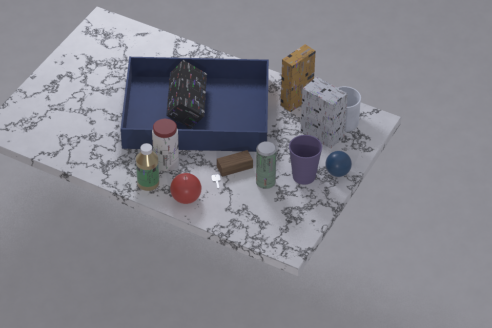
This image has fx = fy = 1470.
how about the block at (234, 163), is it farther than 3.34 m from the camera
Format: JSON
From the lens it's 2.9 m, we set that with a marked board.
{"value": false}

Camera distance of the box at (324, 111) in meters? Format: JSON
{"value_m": 2.91}

